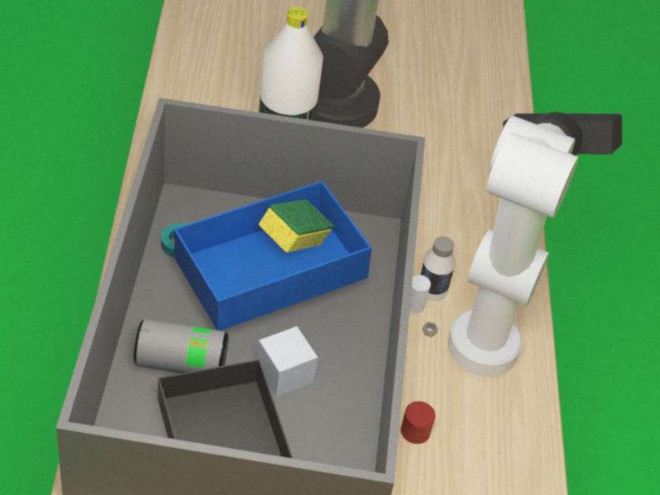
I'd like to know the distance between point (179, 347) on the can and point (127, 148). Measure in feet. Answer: 5 feet
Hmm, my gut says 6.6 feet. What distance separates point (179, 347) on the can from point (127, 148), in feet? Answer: 5 feet
